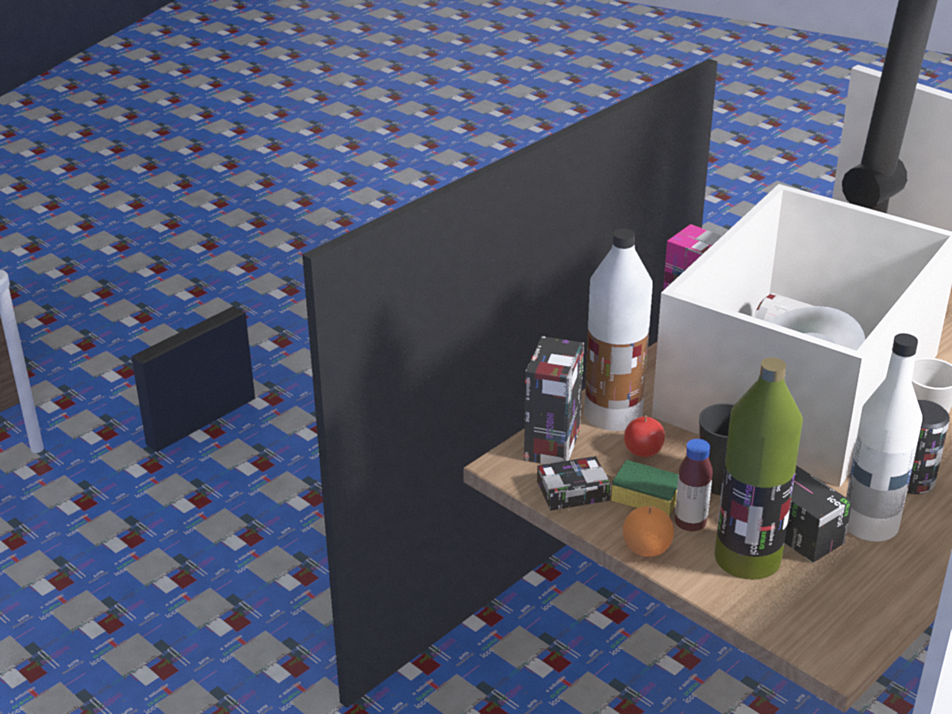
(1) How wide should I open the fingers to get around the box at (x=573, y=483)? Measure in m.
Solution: 0.09
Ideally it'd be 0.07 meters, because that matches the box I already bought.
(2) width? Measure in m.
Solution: 0.09
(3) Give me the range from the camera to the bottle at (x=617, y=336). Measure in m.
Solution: 2.06
